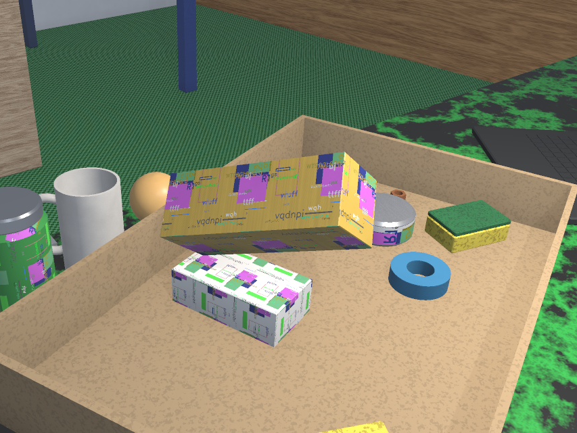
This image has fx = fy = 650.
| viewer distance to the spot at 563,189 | 0.833 meters. |
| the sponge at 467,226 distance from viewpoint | 0.802 meters. |
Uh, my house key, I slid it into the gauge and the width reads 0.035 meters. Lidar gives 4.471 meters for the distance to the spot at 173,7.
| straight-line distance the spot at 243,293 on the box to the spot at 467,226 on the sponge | 0.318 meters. |
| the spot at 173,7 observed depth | 4.471 meters. |
